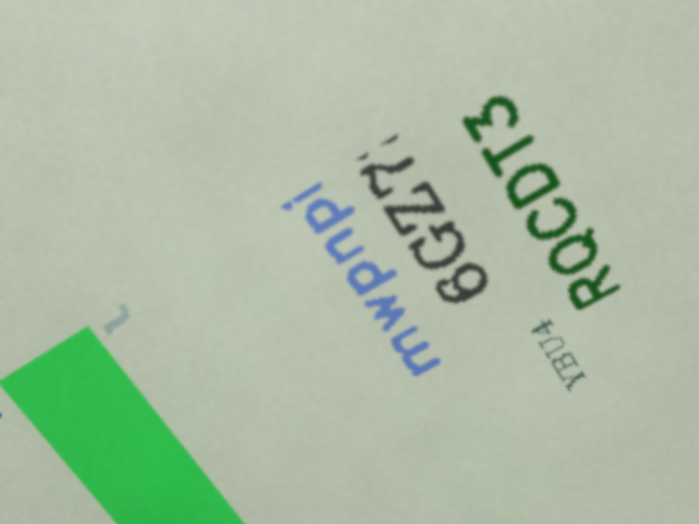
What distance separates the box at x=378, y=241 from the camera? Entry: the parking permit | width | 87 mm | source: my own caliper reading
101 mm
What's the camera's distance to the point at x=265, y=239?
101 mm
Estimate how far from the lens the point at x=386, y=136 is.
97 mm
